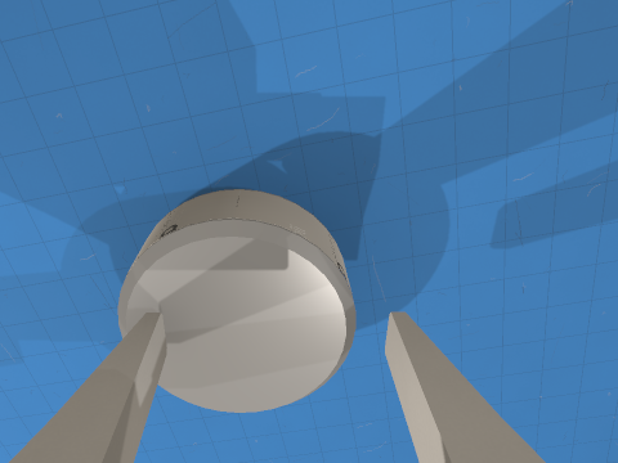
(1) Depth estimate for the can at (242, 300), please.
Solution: about 5.9 inches
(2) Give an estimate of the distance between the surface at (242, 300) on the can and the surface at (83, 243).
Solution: about 3 inches
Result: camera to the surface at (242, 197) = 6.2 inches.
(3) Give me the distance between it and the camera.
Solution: 6.2 inches
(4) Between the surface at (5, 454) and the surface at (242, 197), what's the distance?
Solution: about 8 inches
